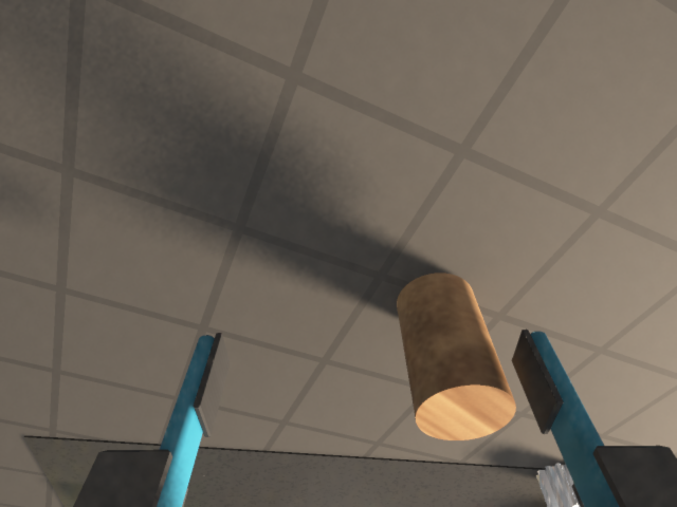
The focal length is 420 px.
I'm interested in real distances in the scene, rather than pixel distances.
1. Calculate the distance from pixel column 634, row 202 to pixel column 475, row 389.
8 centimetres
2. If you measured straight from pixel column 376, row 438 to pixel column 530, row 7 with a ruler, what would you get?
19 centimetres
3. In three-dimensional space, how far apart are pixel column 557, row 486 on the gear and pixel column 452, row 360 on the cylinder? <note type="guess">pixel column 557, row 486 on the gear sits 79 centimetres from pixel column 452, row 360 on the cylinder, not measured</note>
16 centimetres
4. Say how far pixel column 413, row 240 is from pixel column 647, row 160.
7 centimetres
